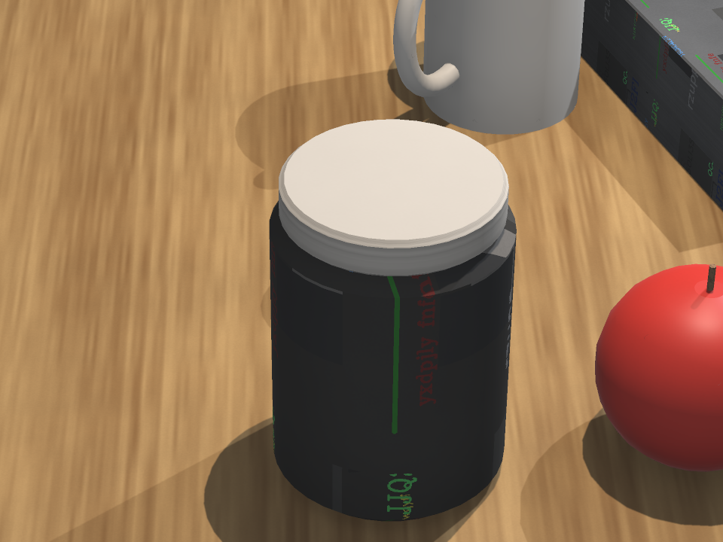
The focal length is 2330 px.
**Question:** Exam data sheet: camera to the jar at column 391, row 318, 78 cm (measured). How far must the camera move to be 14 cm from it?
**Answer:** That comes to 64 cm.

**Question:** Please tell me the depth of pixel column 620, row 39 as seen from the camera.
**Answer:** That's 106.5 cm.

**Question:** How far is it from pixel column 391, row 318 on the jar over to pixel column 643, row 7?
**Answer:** It comes to 31.9 cm.

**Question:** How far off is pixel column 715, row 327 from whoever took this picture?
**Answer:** The depth is 82.4 cm.

